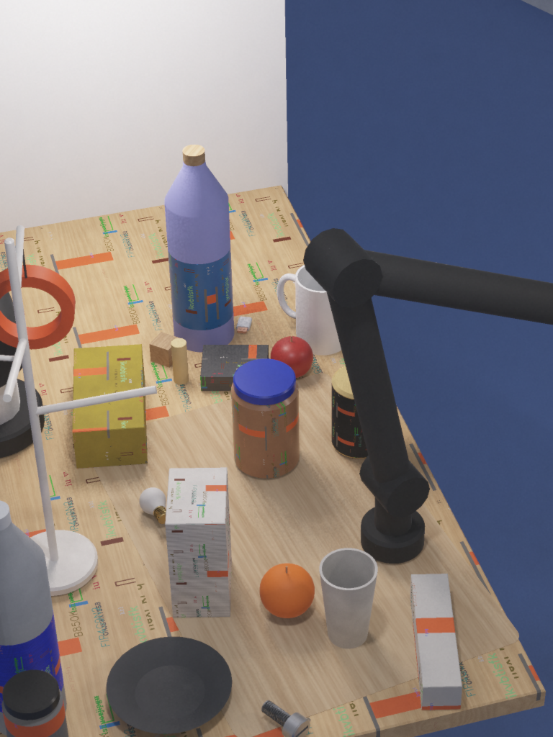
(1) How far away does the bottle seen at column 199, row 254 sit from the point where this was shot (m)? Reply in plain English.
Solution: The camera is separated from the bottle seen at column 199, row 254 by 2.33 metres.
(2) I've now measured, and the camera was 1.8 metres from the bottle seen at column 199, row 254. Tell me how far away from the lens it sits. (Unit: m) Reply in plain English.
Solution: The range from the camera to the bottle seen at column 199, row 254 is 1.8 metres.
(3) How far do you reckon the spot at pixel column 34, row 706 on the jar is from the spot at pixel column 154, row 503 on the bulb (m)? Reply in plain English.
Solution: The vector from the spot at pixel column 34, row 706 on the jar to the spot at pixel column 154, row 503 on the bulb has a length of 0.35 metres.
